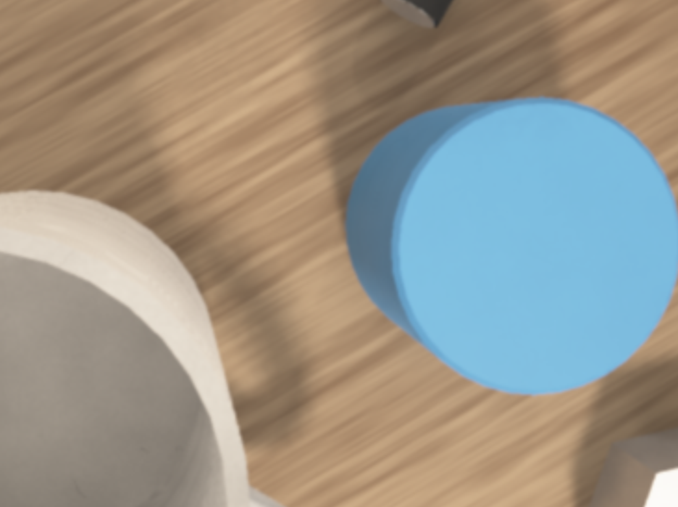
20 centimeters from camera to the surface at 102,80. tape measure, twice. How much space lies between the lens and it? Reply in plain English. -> From what you told me, 20 centimeters.
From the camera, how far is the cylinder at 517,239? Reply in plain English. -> The camera is 17.3 centimeters from the cylinder at 517,239.
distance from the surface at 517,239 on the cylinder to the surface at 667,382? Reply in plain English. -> I get 7.8 centimeters.
